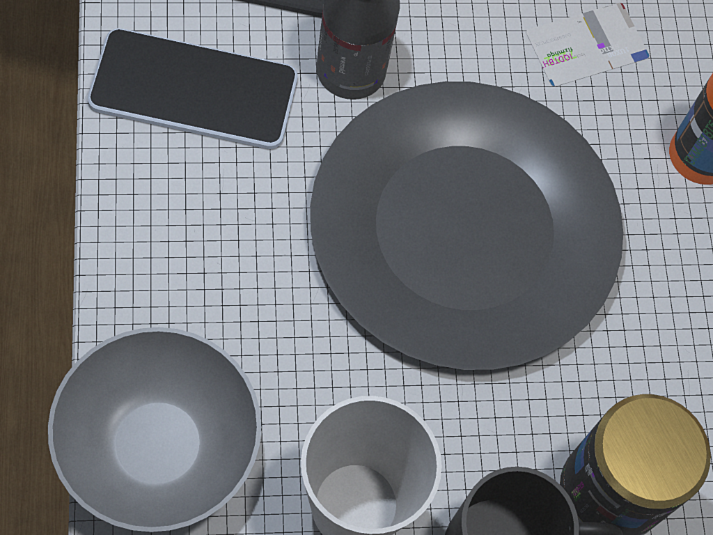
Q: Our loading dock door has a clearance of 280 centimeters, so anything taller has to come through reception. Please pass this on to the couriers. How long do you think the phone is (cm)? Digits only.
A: 14.9
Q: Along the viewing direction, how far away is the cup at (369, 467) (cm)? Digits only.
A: 99
